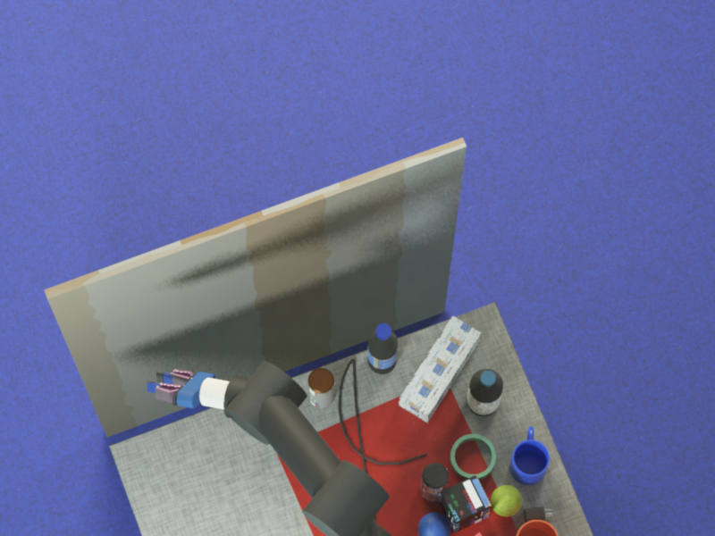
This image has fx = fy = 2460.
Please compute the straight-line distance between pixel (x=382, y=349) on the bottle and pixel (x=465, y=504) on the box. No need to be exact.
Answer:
0.3 m.
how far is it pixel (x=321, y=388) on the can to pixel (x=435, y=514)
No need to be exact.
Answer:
0.3 m.
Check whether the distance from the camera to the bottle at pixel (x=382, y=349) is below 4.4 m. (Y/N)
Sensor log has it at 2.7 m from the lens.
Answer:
Y.
